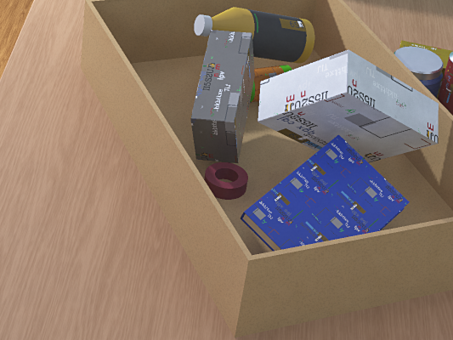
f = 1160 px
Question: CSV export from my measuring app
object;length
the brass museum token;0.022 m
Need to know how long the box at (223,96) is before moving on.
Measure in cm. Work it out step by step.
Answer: Distance ≈ 163.4 cm
Opposite edges: (210, 160), (235, 31)
Size in pixels = √((235 - 210)² + (160 - 31)²) = 131 px
True size = distance · size in pixels / focal length = 163.4 · 131 / 1160 = 18.5 cm
